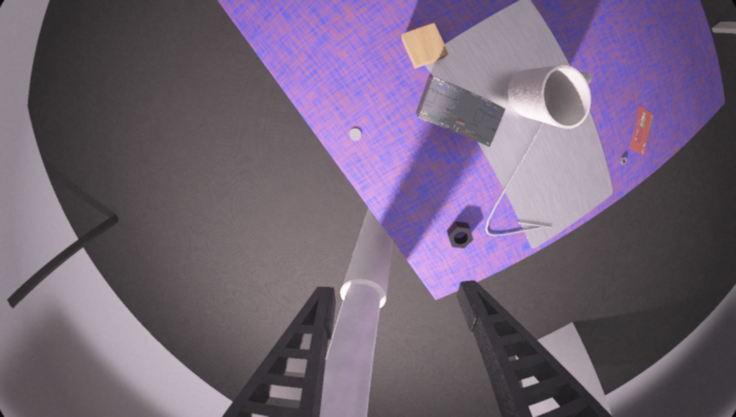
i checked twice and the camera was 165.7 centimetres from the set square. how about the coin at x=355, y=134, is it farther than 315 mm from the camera yep
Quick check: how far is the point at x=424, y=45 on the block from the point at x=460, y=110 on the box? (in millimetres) ~96 mm
